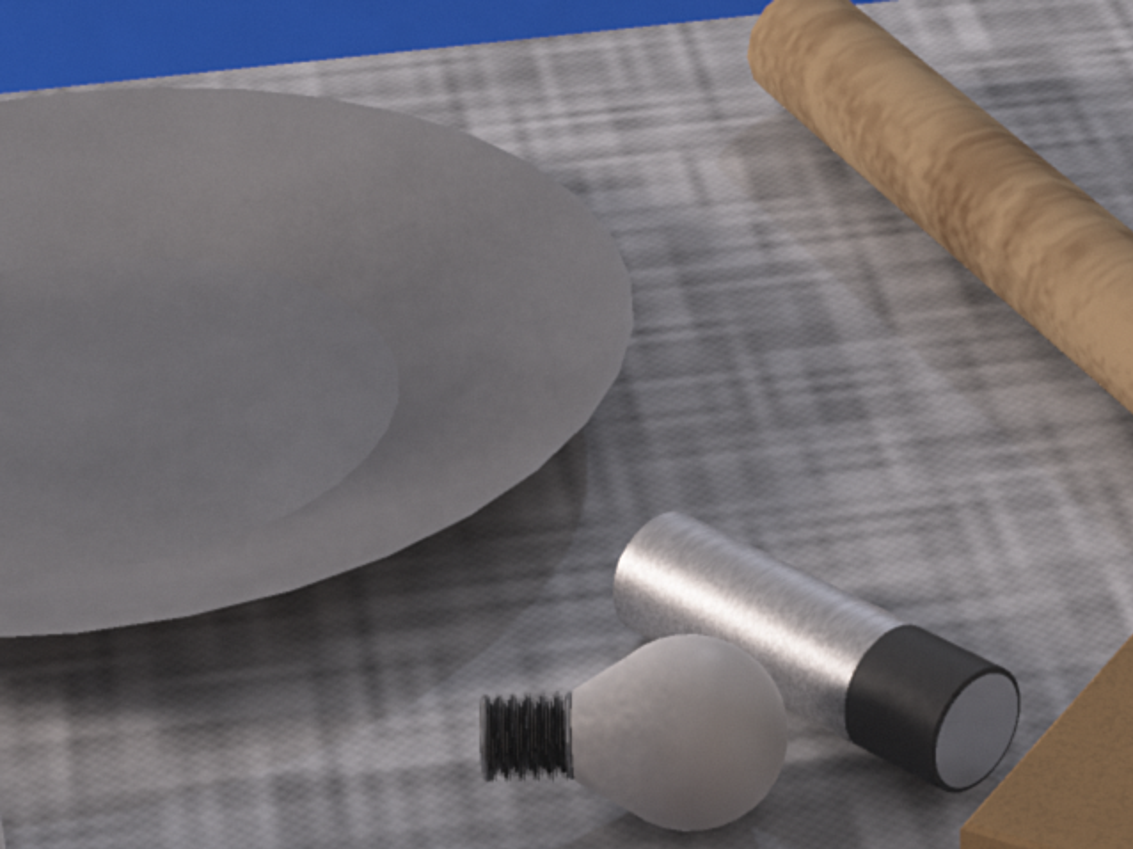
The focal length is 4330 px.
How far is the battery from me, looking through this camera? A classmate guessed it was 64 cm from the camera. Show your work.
Real span ≈ 2.0 cm
Edge pixels: (787, 707), (845, 592)
Span in the image = sqrt((845 - 787)^2 + (707 - 592)^2) = 129 px
Distance from the camera = focal length * real span / span in the image = 4330 * 2.0 / 129 = 67.1 cm
